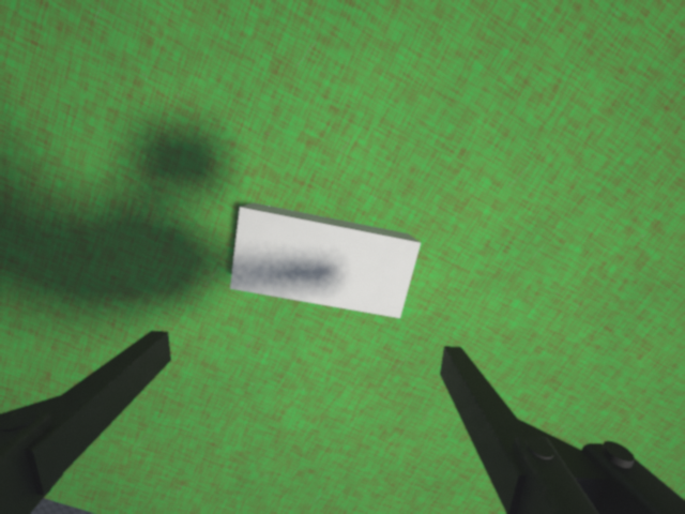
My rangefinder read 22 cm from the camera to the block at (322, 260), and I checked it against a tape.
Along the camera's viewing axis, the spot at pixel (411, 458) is 31.7 cm out.
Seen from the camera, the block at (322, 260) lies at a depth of 22 cm.
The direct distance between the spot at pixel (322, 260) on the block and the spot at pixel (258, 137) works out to 10.7 cm.
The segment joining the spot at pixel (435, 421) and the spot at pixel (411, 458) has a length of 5.1 cm.
